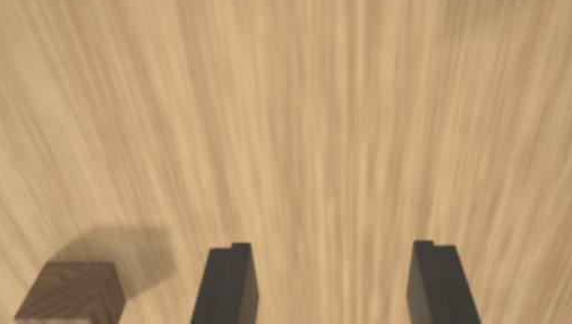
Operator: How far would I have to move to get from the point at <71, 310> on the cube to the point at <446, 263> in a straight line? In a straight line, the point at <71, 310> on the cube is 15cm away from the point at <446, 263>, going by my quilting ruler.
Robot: 15cm
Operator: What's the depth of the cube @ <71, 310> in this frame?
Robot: ~18.4cm
